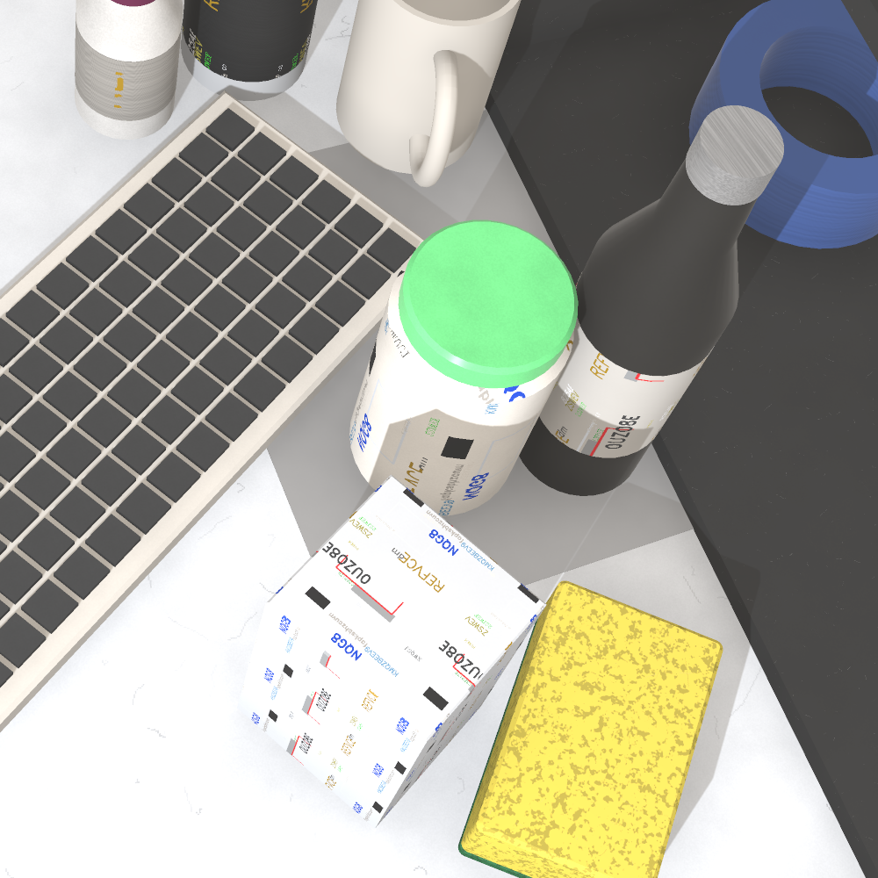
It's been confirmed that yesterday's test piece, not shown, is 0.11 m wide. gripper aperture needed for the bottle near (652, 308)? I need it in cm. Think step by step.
Depth: about 71.6 cm
Opposite edges: (586, 266), (722, 332)
Apparent size = sqrt((722 - 586)^2 + (332 - 266)^2) = 151 px
Focal length: about 1870 px
Physical size = depth * apparent size / focal length = 71.6 * 151 / 1870 = 5.8 cm
